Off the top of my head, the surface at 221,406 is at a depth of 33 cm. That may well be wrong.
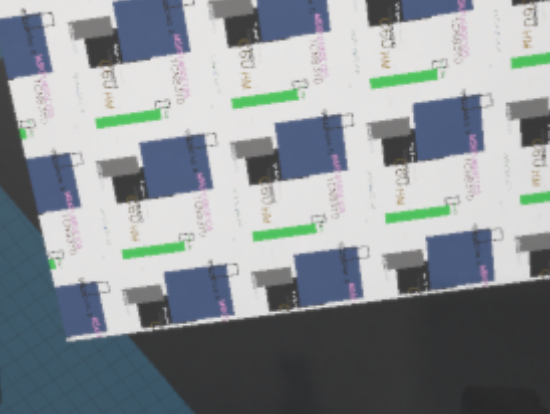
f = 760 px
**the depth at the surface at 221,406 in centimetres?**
about 43.5 cm

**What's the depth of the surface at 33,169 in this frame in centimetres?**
about 40.5 cm

